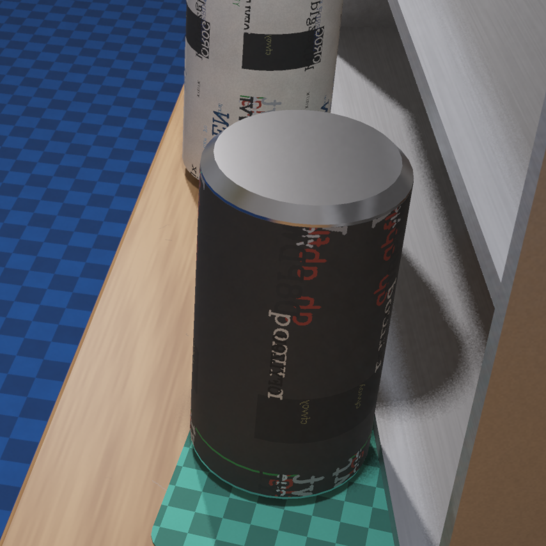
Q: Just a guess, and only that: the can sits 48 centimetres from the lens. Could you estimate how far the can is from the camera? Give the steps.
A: Real span: about 6.4 cm
Endpoints: (195, 287), (390, 320)
Span in the image = sqrt((390 - 195)^2 + (320 - 287)^2) = 198 px
Focal length: about 1140 px
Depth = focal length * real span / span in the image = 1140 * 6.4 / 198 = 36.8 cm
